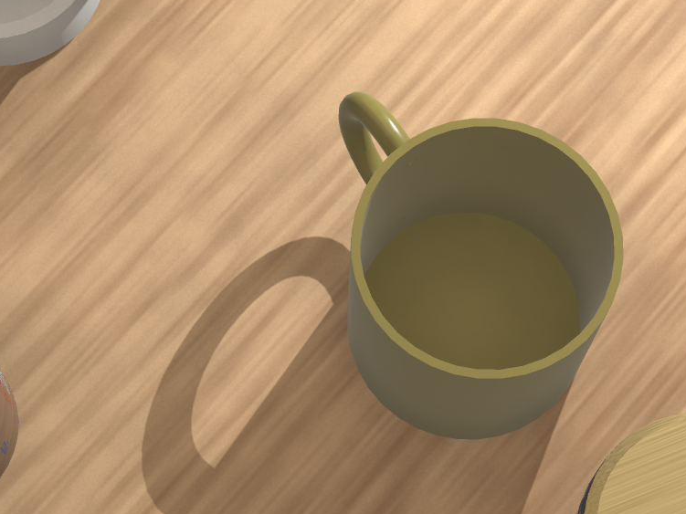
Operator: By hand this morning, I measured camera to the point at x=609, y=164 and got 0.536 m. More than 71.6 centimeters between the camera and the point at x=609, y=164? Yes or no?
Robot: no
